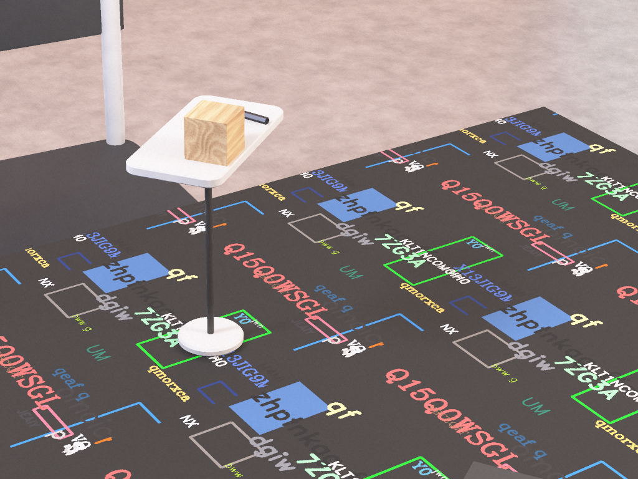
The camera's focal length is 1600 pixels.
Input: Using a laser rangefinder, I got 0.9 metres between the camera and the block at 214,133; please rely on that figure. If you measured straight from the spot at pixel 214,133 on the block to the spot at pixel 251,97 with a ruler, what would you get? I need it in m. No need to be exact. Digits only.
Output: 1.8
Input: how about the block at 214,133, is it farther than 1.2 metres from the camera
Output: nope
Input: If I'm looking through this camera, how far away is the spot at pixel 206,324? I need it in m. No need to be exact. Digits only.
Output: 1
